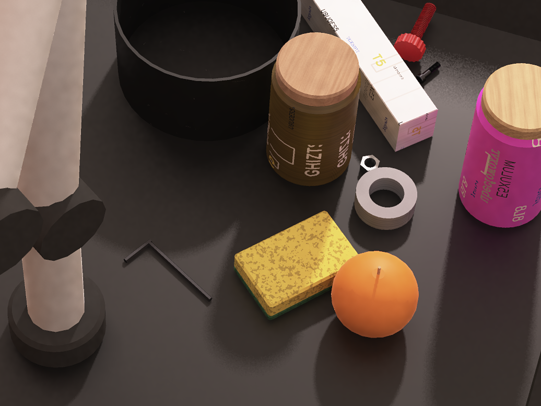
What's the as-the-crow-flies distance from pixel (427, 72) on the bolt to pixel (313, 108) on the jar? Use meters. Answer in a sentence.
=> Measured point to point, pixel (427, 72) on the bolt and pixel (313, 108) on the jar are 0.21 m apart.
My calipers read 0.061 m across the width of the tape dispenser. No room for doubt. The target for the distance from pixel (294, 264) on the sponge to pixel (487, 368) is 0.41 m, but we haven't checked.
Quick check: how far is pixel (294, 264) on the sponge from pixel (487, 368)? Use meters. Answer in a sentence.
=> The direct distance between pixel (294, 264) on the sponge and pixel (487, 368) works out to 0.19 m.
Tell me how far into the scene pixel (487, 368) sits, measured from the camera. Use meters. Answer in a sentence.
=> The depth of pixel (487, 368) is 1.73 m.
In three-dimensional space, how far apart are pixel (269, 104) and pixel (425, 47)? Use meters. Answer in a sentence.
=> The straight-line distance between pixel (269, 104) and pixel (425, 47) is 0.17 m.
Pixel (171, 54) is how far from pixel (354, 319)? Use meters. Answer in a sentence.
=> The segment joining pixel (354, 319) and pixel (171, 54) has a length of 0.35 m.
